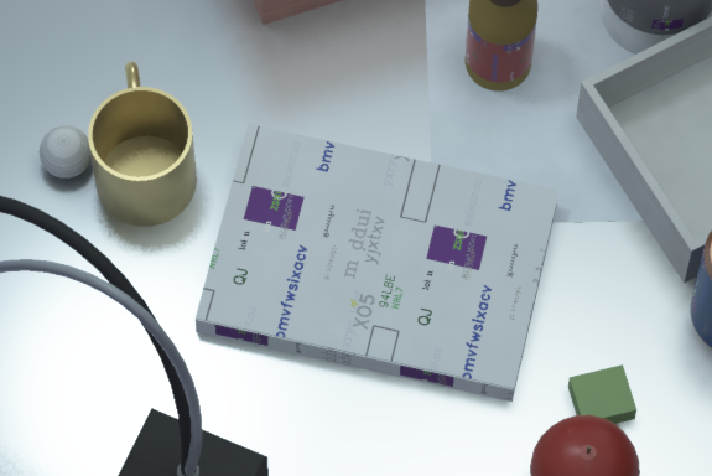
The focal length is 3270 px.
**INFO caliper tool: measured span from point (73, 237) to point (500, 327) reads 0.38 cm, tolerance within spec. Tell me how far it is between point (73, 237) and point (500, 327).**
About 0.38 m, going by the photo. Is 0.38 cm a typo?

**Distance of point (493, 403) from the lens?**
2.41 m

